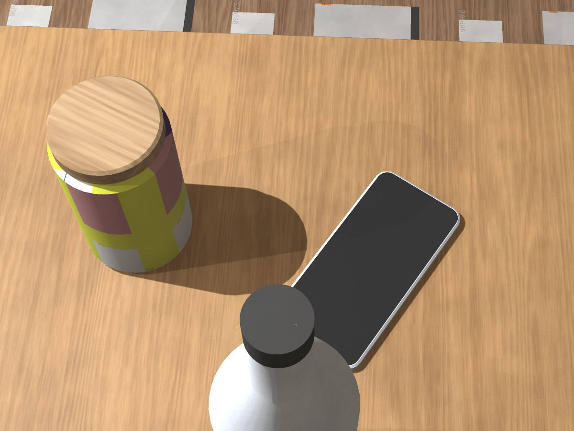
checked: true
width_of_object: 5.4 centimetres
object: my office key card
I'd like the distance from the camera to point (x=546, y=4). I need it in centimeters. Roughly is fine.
162 centimetres

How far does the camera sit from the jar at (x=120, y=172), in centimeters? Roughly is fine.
61 centimetres

